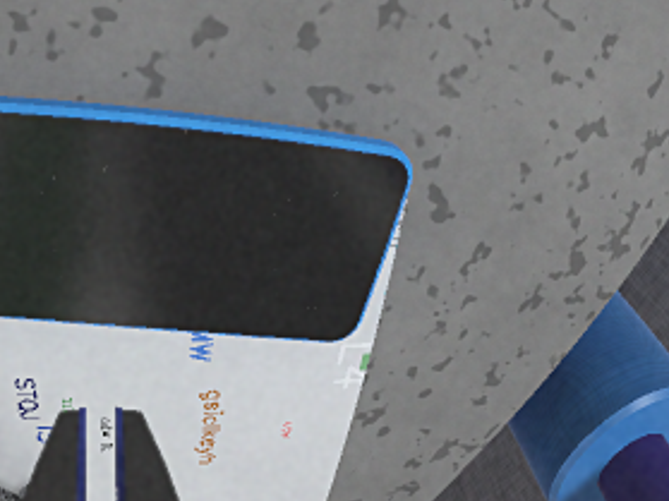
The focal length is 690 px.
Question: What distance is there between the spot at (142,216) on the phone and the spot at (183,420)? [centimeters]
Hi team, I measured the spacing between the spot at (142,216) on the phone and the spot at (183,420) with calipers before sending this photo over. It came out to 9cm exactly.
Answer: 9 cm

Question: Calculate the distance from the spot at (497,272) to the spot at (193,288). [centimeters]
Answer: It comes to 10.8 cm.

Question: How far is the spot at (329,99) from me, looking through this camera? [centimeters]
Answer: The depth is 18.9 cm.

